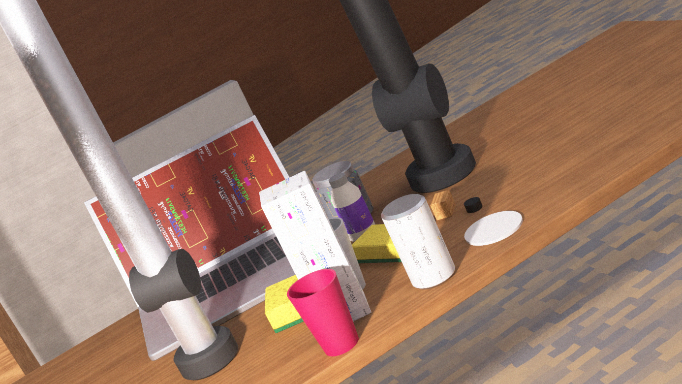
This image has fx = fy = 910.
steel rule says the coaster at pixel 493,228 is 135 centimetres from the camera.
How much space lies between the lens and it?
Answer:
It's 135 centimetres away.
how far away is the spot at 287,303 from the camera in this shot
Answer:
It's 134 centimetres away.
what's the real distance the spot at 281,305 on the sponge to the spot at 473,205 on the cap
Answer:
34 centimetres
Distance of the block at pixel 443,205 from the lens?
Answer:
That's 146 centimetres.
